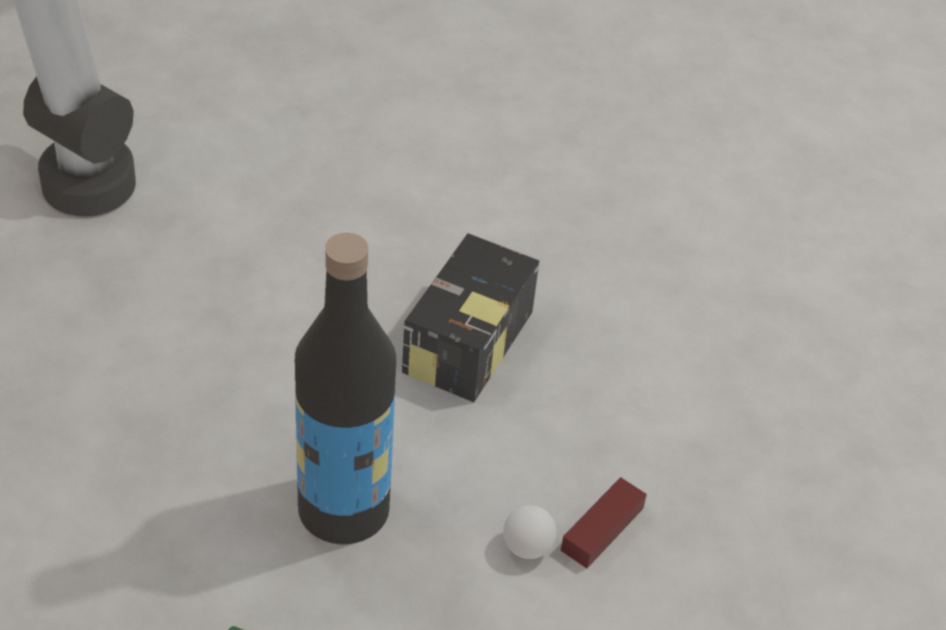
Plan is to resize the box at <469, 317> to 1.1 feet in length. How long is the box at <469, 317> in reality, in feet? Roughly 0.5 feet.
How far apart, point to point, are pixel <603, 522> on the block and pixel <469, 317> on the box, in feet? It's about 0.7 feet.
